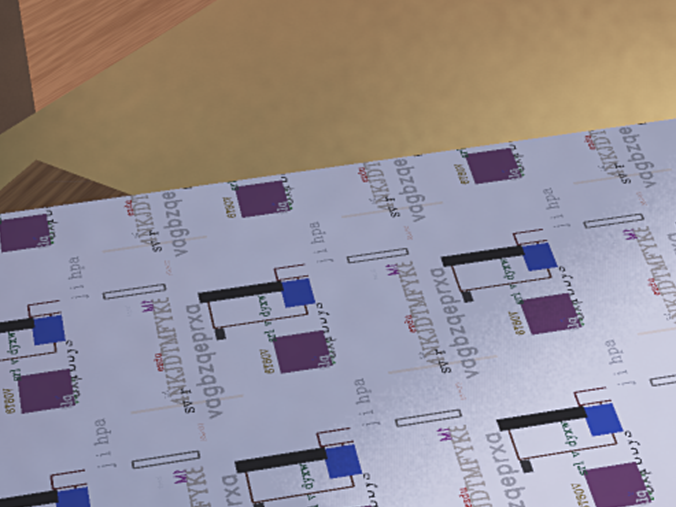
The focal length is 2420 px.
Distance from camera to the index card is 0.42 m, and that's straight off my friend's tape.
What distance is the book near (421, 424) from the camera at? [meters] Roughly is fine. 0.48
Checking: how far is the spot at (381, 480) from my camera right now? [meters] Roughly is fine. 0.47
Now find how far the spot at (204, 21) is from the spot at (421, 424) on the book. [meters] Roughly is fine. 0.21
